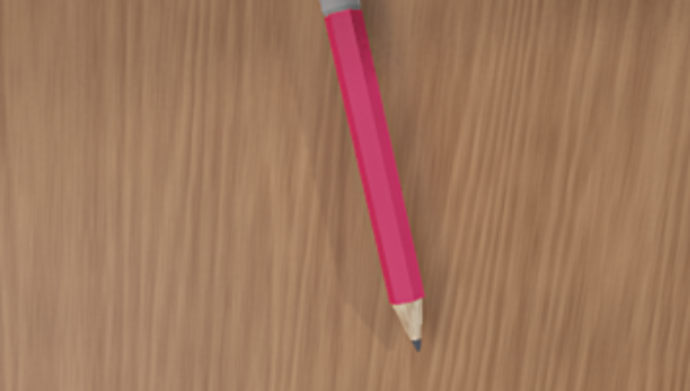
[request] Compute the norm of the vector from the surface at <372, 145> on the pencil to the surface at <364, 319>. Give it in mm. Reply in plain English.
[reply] About 48 mm.
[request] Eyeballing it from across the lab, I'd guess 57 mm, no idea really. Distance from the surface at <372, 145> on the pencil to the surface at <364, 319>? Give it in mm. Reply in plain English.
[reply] The distance is about 48 mm.
